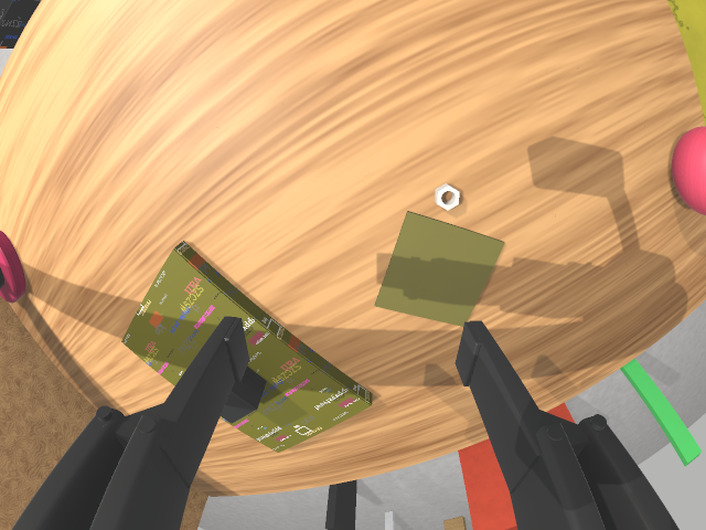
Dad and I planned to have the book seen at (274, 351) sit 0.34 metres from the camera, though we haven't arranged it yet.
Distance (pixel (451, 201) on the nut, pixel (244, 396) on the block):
0.19 metres
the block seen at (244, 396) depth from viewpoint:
0.2 metres
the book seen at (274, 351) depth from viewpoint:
0.22 metres
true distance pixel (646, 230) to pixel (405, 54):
0.23 metres
